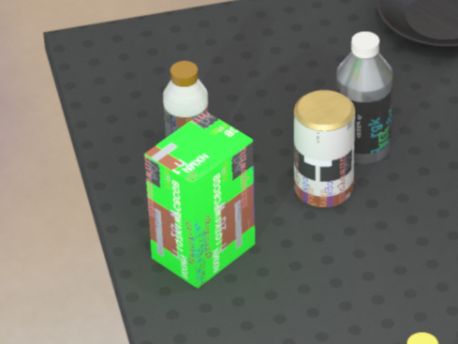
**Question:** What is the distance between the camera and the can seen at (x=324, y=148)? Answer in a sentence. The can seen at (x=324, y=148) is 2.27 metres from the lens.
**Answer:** That's 2.27 metres.

